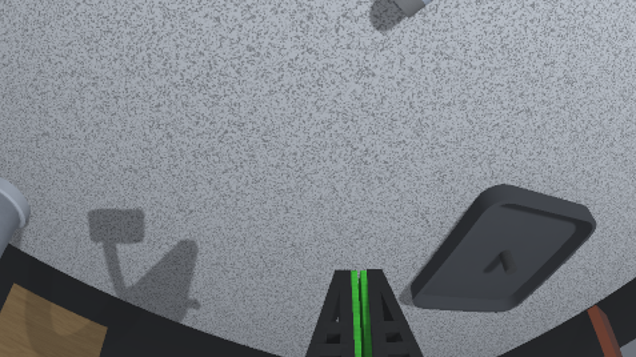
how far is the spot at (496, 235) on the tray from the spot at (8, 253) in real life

My estimate is 226.5 centimetres.

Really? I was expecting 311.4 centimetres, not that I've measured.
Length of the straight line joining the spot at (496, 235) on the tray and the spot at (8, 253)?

~226.5 centimetres

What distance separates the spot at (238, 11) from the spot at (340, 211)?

It comes to 23.9 centimetres.

